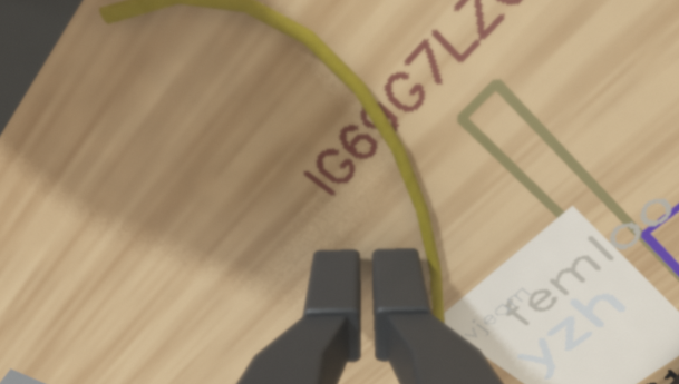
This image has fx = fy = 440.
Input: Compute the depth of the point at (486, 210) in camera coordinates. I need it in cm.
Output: 10.2
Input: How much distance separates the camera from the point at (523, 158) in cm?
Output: 9.6
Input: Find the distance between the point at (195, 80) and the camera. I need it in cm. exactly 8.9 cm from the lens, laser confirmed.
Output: 8.9
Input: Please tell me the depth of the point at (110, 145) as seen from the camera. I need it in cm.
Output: 9.5
